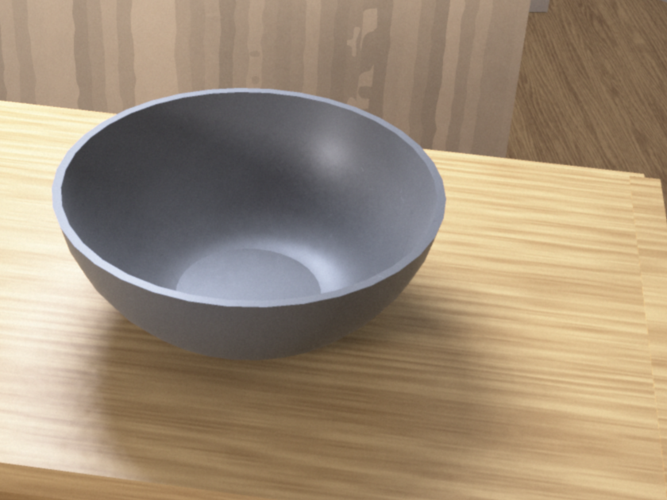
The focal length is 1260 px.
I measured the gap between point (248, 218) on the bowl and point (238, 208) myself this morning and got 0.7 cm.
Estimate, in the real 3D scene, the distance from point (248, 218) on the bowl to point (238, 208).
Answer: 0.7 cm
